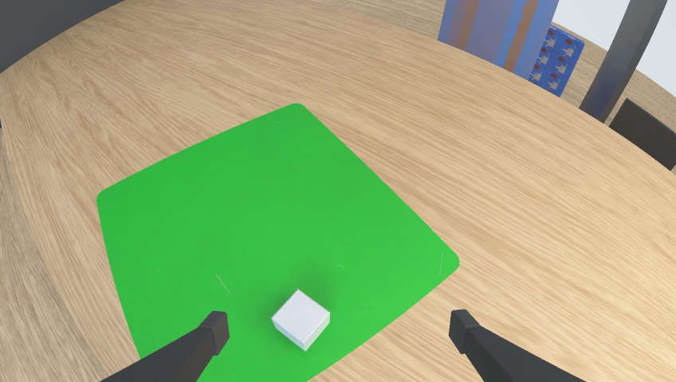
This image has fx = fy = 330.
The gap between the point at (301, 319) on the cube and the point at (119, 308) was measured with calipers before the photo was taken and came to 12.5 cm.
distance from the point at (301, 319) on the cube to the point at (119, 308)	12.5 cm
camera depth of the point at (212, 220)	22 cm
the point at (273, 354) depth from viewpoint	16.6 cm
